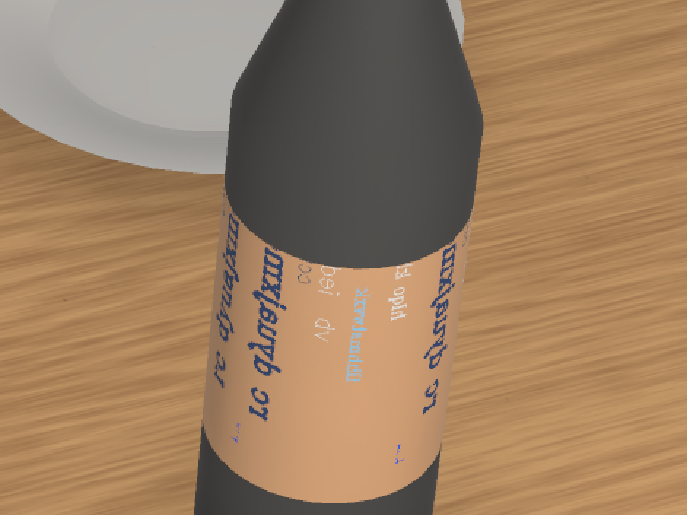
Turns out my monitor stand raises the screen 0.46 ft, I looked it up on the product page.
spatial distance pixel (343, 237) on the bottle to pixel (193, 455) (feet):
0.5
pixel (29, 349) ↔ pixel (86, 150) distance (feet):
0.2
